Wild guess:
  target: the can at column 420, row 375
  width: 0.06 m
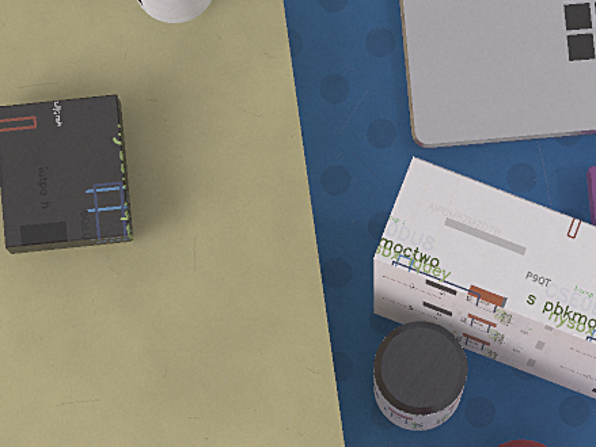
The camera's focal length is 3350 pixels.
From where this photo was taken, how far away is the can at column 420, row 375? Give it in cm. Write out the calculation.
Actual size ~ 5.2 cm
Edge pixels: (374, 375), (466, 375)
Apparent size = 466 - 374 = 92 px
Depth = focal length * actual size / apparent size = 3350 * 5.2 / 92 = 189.3 cm
